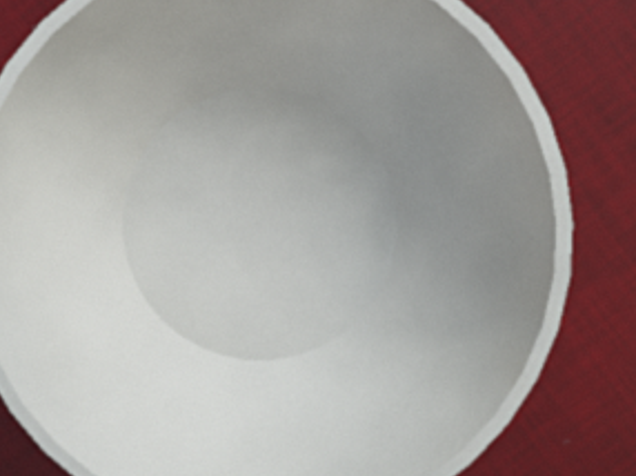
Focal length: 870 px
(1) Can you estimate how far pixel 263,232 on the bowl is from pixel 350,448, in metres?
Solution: 0.051 m
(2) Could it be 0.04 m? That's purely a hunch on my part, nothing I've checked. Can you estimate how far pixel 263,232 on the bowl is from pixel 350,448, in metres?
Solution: 0.051 m
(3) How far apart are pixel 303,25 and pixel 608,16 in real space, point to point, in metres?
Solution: 0.072 m
